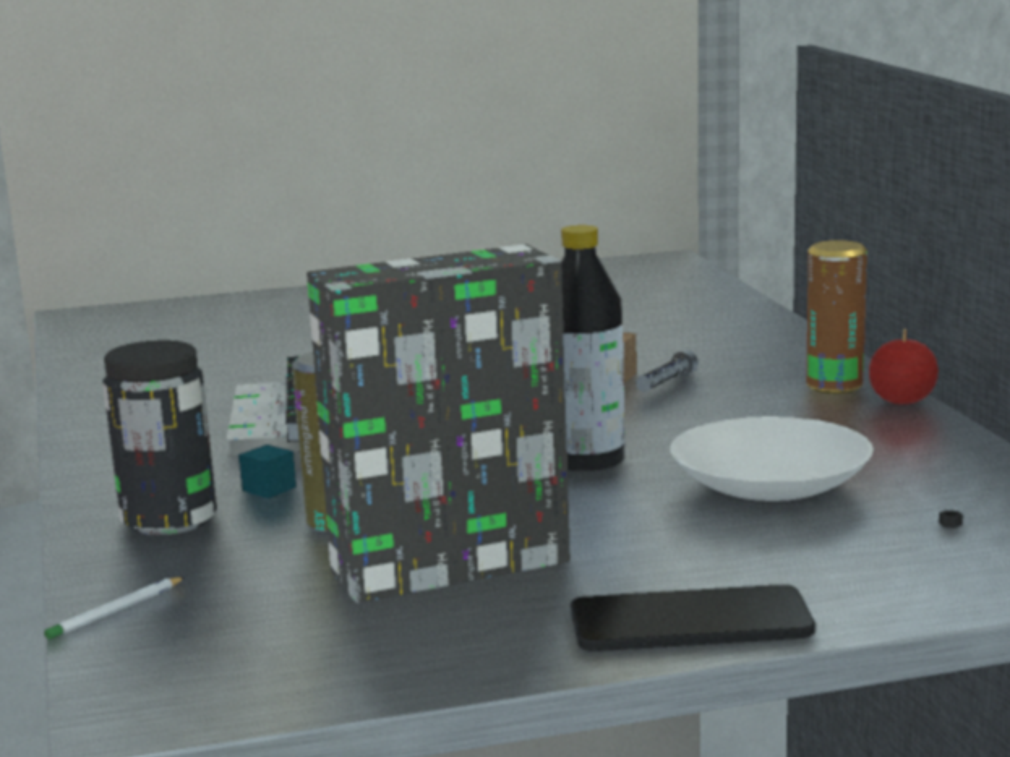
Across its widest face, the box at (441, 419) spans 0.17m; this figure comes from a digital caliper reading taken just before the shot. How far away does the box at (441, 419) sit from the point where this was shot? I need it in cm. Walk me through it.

Actual size = 17.0 cm (your figure)
Edge pixels: (319, 433), (565, 413)
Size in pixels = √((565 - 319)² + (433 - 413)²) = 247 px
Focal length ≈ 1810 px
Distance from the camera = focal length · actual size / size in pixels = 1810 · 17.0 / 247 = 124.6 cm
